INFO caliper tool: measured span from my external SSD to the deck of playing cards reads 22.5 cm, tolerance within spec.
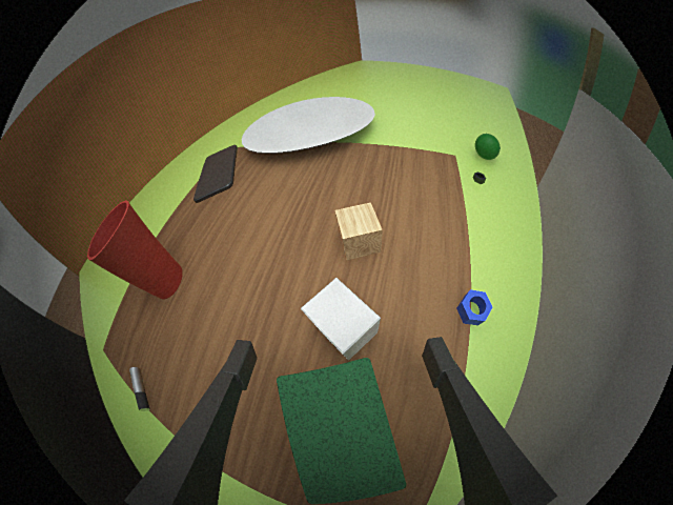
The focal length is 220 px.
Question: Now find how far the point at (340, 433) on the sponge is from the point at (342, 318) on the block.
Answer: Around 7.6 cm

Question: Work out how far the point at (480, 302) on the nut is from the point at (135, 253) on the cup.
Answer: Around 31.5 cm

